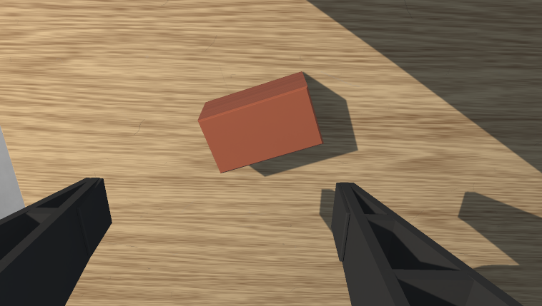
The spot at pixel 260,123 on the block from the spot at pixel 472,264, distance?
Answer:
About 19.9 centimetres.
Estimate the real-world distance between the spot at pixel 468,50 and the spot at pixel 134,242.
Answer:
About 24.3 centimetres.
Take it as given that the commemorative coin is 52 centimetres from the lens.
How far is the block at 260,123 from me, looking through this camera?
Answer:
About 18.9 centimetres.
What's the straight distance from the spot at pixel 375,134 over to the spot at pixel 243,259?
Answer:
About 12.8 centimetres.
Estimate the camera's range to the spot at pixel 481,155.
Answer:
About 23.5 centimetres.
